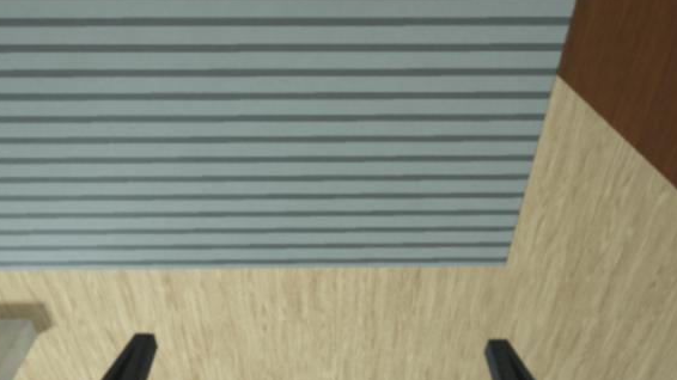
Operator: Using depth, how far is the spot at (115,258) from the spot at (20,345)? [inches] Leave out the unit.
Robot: 61.5
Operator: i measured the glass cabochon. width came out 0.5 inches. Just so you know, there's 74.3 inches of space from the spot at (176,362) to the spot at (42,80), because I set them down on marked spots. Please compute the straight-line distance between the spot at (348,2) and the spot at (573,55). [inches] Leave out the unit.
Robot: 33.2
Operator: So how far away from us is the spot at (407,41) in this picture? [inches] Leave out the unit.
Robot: 18.4
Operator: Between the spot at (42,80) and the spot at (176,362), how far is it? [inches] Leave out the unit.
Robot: 74.3
